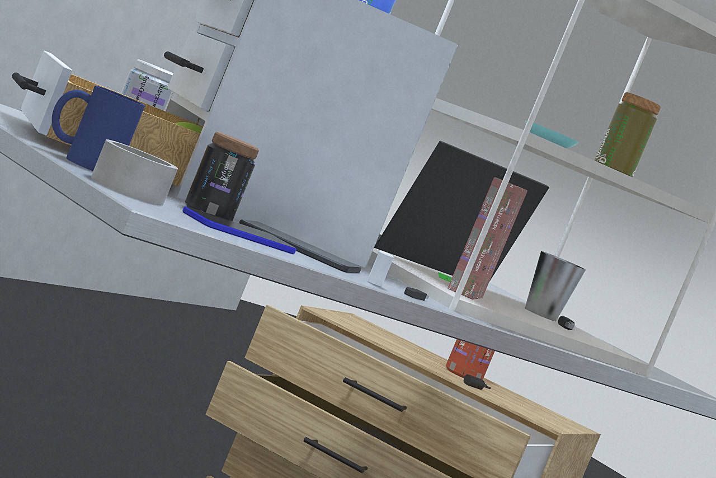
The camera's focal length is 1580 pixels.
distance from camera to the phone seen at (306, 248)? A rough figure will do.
7 feet.

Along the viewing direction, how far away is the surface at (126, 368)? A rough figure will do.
17 feet.

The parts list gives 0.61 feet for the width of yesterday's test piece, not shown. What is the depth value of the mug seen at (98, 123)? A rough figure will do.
6 feet.

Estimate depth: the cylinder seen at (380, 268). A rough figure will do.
7 feet.

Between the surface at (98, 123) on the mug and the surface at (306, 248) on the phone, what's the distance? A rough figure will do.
1 foot.

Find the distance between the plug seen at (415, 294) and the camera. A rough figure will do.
7 feet.

